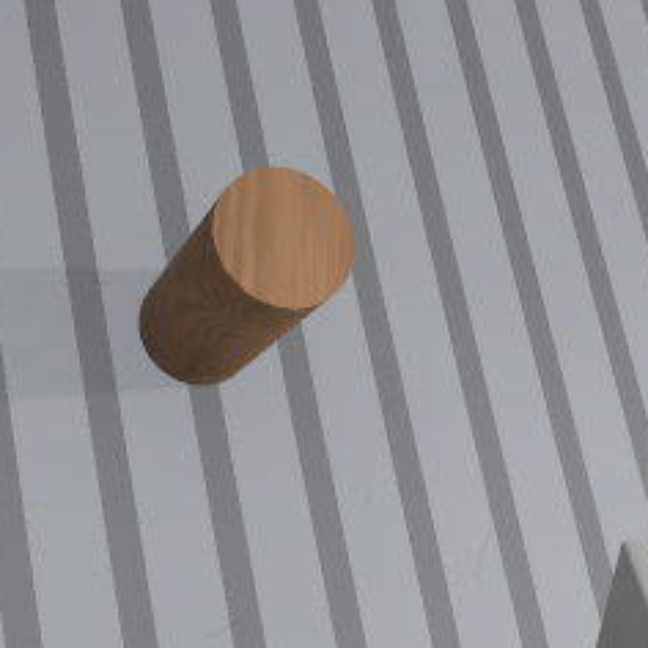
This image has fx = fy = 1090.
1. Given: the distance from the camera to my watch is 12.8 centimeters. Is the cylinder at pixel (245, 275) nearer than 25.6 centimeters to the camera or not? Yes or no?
Yes.
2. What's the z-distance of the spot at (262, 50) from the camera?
Looks like 30.4 centimeters.
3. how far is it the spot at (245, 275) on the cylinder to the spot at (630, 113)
That's roughly 18.7 centimeters.
